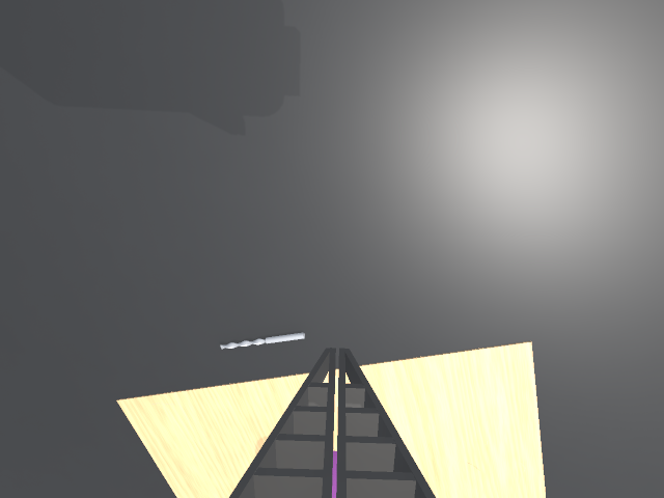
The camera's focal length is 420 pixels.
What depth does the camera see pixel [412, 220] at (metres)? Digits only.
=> 0.217
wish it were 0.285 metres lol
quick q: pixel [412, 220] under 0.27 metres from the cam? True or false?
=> true
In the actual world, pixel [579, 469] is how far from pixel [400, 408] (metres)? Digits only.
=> 0.13
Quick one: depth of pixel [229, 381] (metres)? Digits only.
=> 0.278
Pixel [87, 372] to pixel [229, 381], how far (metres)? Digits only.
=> 0.102
